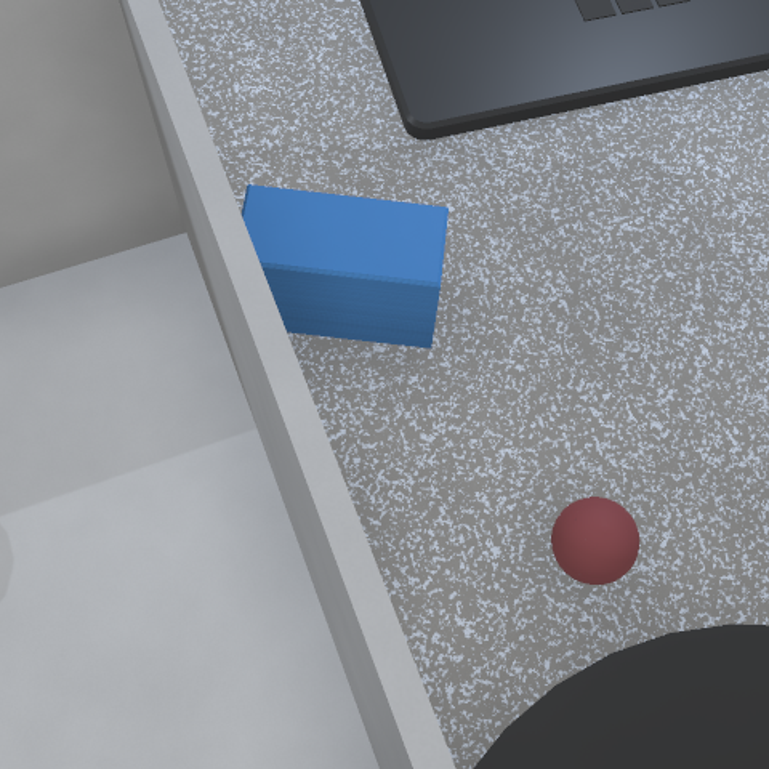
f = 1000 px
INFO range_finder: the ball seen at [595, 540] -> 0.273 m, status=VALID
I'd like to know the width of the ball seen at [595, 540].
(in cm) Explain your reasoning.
Distance from the camera ~ 27.3 cm (as stated)
Edge pixels: (551, 540), (638, 540)
Span in the image = 638 - 551 = 87 px
Actual span = distance from the camera * span in the image / focal length = 27.3 * 87 / 1000 = 2.4 cm
